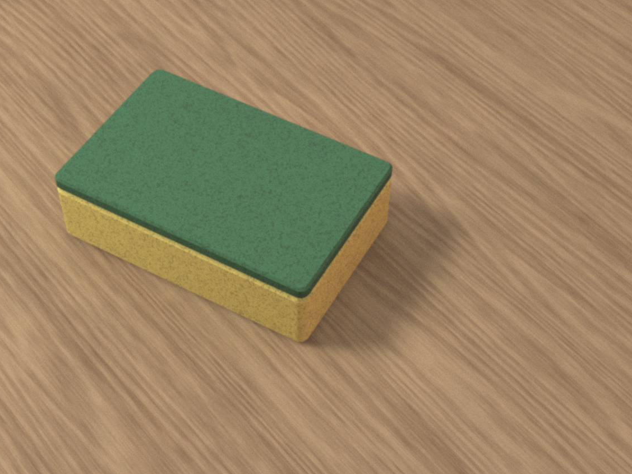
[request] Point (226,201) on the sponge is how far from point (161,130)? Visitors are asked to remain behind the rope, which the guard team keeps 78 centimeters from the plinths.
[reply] approx. 4.7 centimeters
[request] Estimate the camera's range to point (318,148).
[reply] approx. 46.6 centimeters
